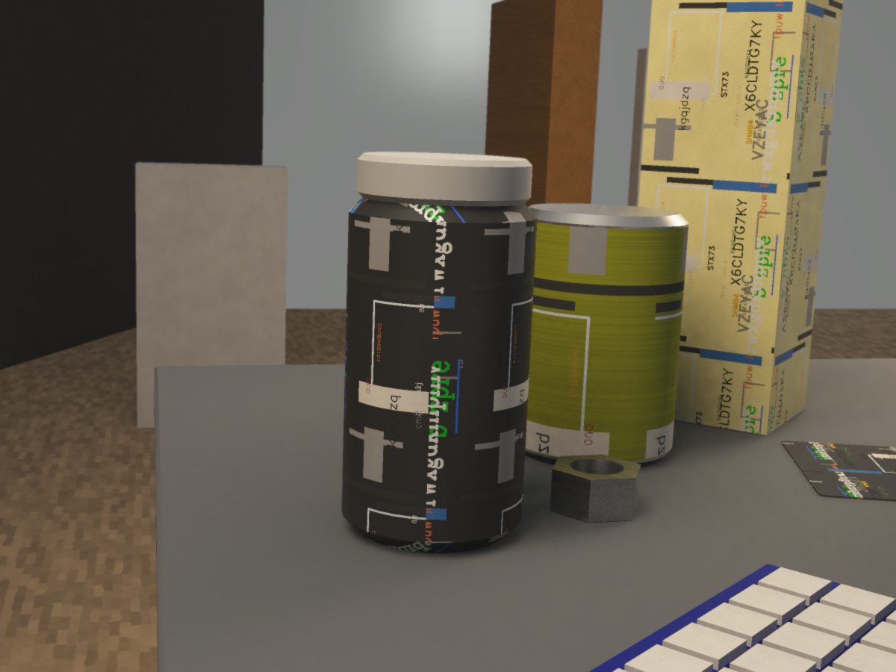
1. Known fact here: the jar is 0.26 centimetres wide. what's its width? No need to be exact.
It looks closer to 6 centimetres, so I'd double-check that 0.26 centimetres.
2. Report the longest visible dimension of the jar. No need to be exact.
about 14 centimetres
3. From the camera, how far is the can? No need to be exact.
about 51 centimetres
